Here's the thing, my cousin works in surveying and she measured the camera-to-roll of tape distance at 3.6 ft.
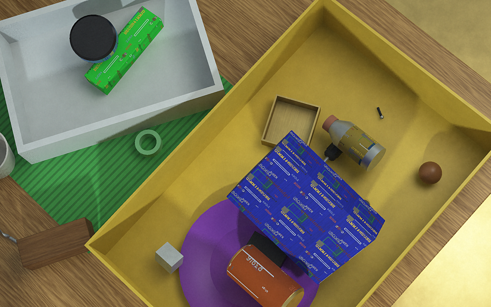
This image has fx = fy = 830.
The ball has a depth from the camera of 3.4 ft.
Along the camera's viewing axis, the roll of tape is 3.6 ft out.
